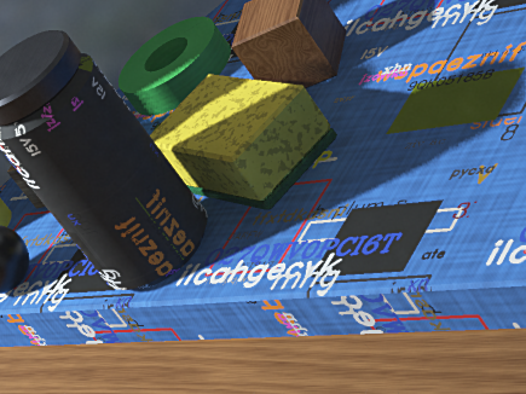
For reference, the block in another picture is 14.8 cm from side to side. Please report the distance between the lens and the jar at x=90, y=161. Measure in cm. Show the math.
Actual span: about 6.5 cm
Edges: (41, 199), (141, 124)
Span in pixels = sqrt((141 - 41)^2 + (199 - 124)^2) = 125 px
Focal length: about 1920 px
Distance from the camera = focal length * actual span / span in pixels = 1920 * 6.5 / 125 = 99.8 cm
